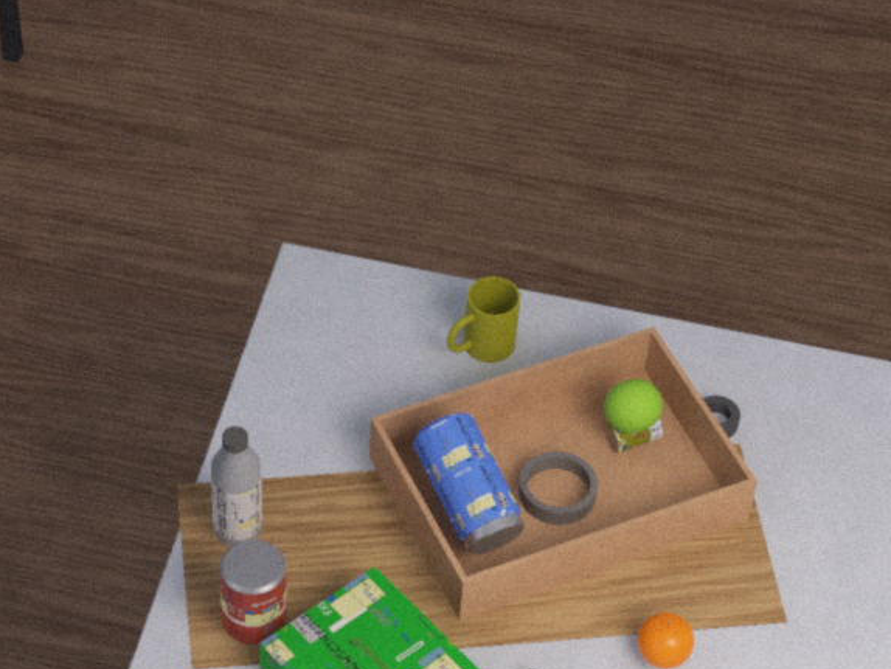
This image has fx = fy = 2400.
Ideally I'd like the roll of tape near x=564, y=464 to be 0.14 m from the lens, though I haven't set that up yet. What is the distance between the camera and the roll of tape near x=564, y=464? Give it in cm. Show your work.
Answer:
Physical size ≈ 9.7 cm
Edge pixels: (519, 488), (596, 488)
Size in the image = 596 - 519 = 77 px
Depth = focal length × physical size / size in the image = 2400 × 9.7 / 77 = 302.3 cm
